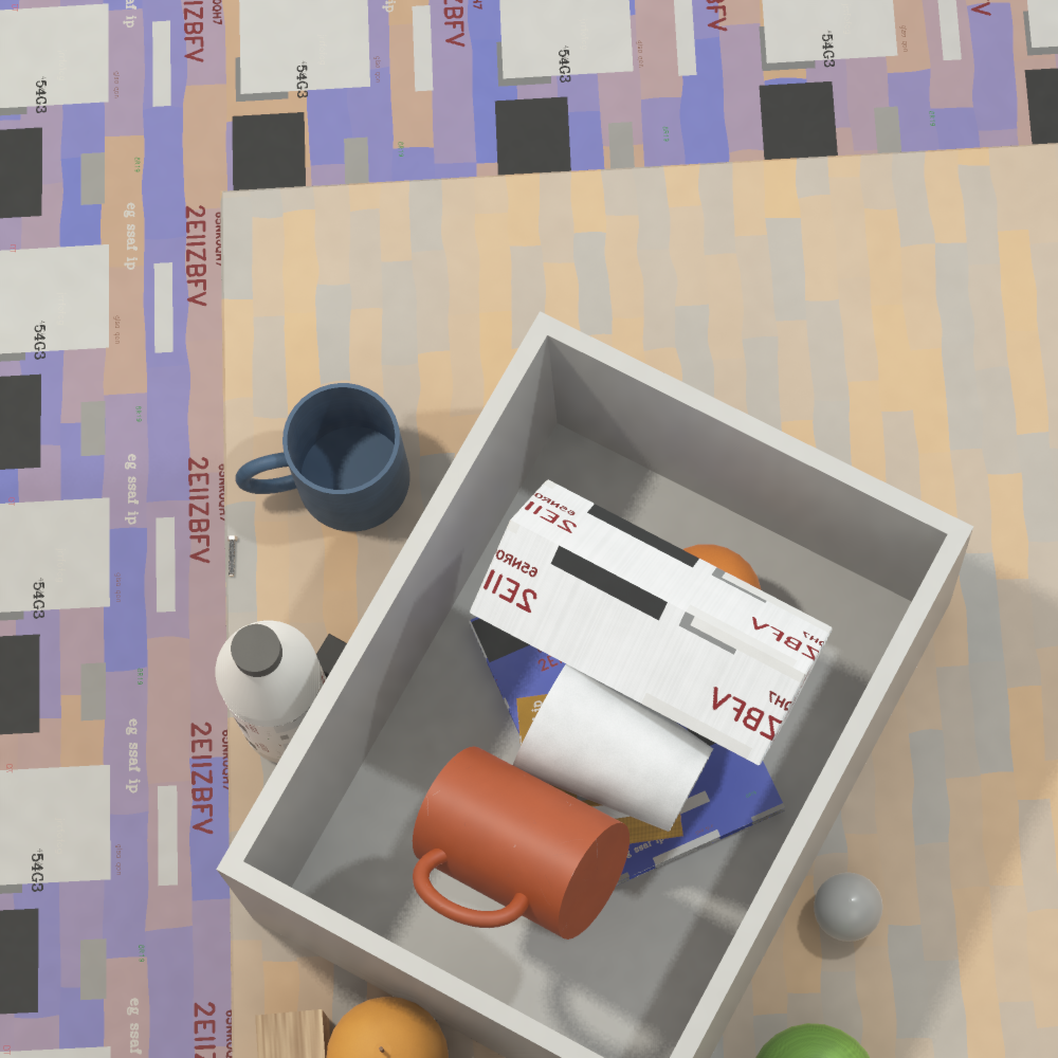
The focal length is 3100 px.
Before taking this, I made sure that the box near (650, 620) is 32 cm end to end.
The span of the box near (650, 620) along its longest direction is 32 cm.
